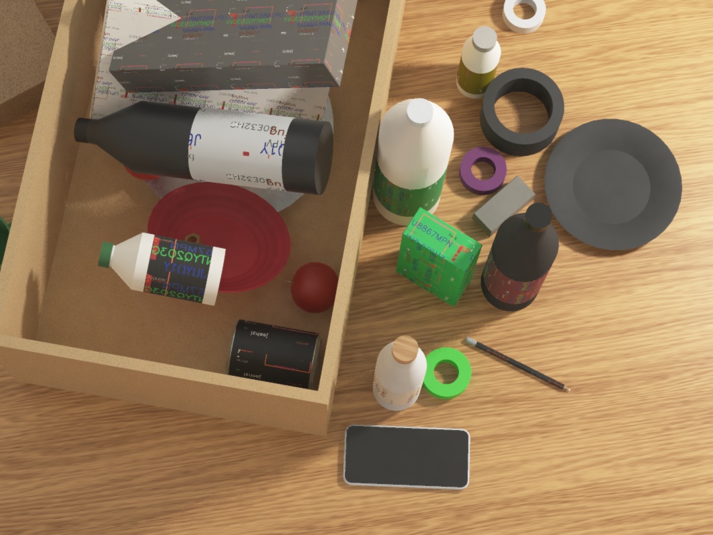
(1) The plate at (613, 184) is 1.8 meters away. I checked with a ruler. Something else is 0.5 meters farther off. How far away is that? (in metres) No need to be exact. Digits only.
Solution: 2.3
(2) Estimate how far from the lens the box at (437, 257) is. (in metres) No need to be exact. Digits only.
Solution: 1.6
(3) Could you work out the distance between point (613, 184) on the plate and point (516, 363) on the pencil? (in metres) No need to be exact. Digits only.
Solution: 0.2
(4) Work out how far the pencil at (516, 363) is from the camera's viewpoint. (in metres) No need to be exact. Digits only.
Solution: 1.7
